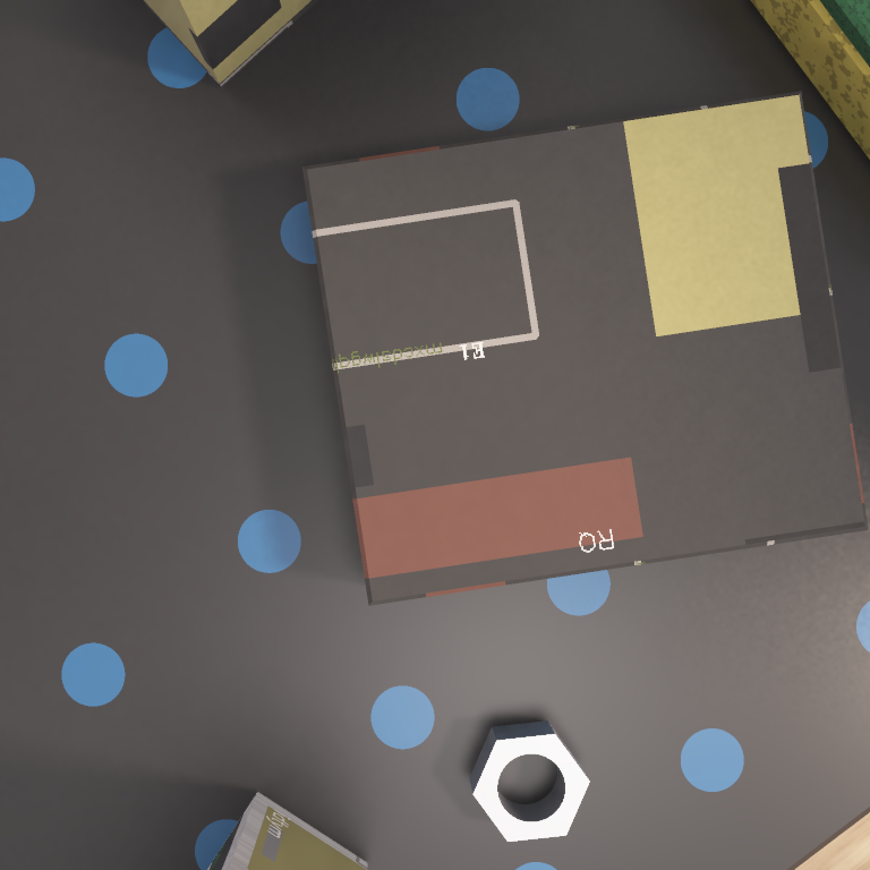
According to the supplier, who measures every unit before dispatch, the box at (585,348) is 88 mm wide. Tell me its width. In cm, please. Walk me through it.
Actual size ≈ 8.8 cm, as given
Answer: 8.8 cm
